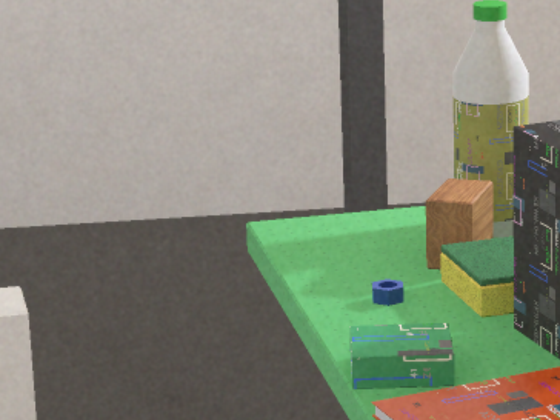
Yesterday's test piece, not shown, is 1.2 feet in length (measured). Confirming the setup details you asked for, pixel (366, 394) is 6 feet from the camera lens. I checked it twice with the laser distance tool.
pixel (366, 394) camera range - 6 feet
